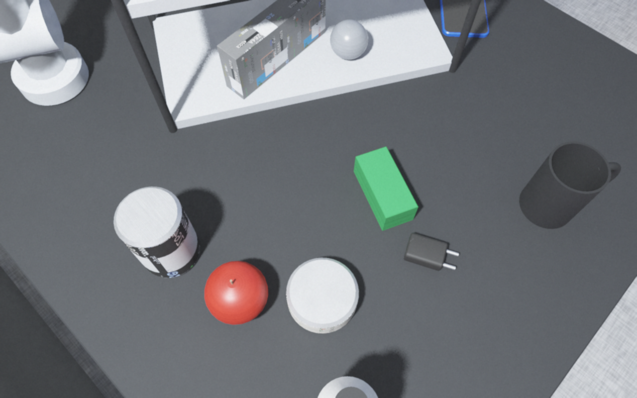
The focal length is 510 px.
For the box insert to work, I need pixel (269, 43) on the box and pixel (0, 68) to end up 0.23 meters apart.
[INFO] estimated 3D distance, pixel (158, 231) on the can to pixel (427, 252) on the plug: 0.321 meters
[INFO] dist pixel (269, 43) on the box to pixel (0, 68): 0.434 meters
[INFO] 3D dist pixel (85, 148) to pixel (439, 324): 0.537 meters
